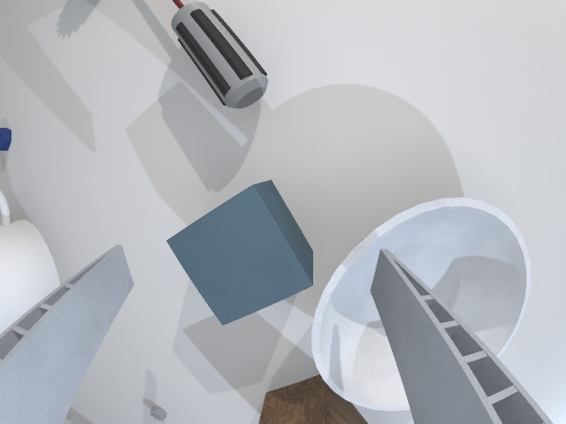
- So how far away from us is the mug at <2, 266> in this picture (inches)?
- 3.8 inches.
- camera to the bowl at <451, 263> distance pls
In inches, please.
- 4.2 inches.
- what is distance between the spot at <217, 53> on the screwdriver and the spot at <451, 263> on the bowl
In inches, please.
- 5.5 inches.
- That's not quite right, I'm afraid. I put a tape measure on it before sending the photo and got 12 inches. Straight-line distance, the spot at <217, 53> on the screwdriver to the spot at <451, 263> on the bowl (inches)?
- 12 inches.
